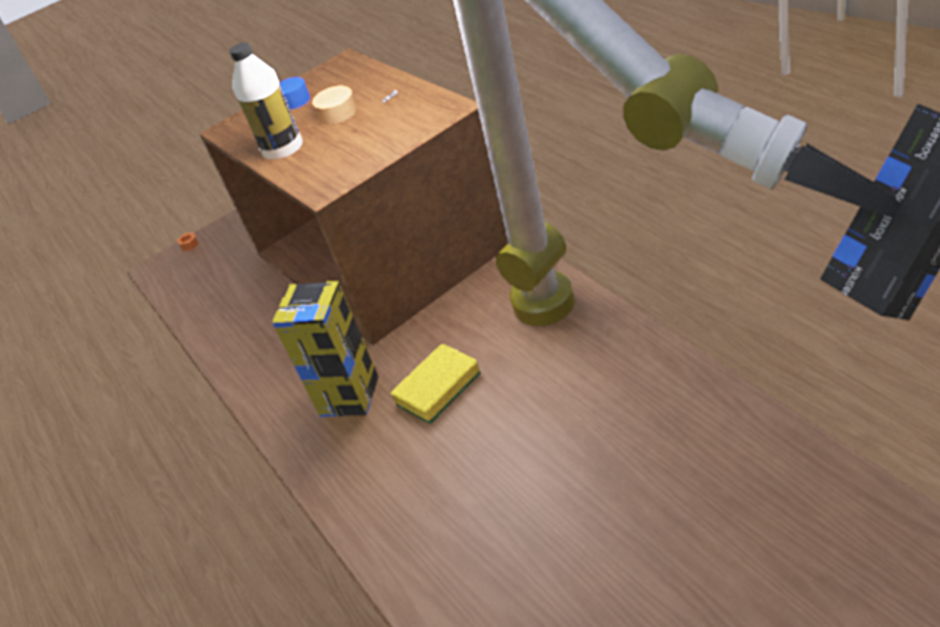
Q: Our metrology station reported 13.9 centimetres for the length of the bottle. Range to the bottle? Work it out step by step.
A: Physical size = 13.9 cm (given)
Edge pixels: (238, 45), (285, 155)
Size in pixels = sqrt((285 - 238)^2 + (155 - 45)^2) = 120 px
Focal length ≈ 970 px
Depth = focal length * physical size / size in pixels = 970 * 13.9 / 120 = 112.4 cm
